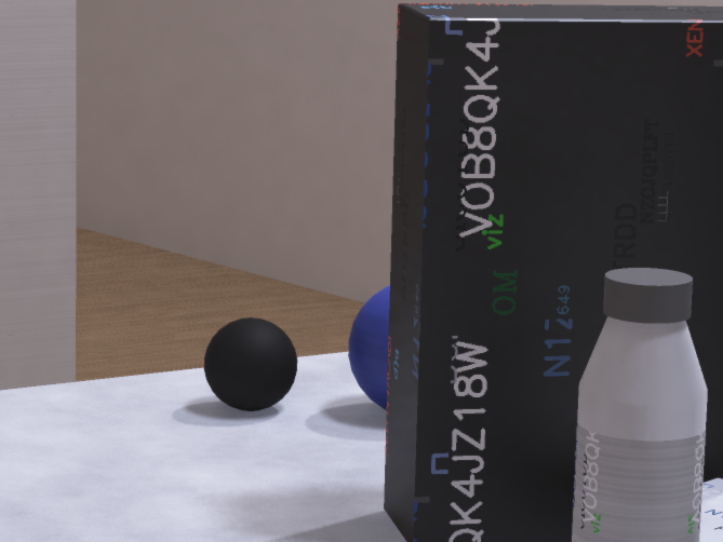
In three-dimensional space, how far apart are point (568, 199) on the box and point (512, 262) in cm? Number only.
3.2
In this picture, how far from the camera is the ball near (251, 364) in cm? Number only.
113.4
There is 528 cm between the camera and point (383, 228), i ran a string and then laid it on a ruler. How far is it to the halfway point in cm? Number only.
264
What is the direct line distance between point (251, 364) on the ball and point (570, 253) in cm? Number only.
25.3
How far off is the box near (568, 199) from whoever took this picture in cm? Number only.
101.5
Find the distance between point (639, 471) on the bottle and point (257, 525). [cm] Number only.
21.9
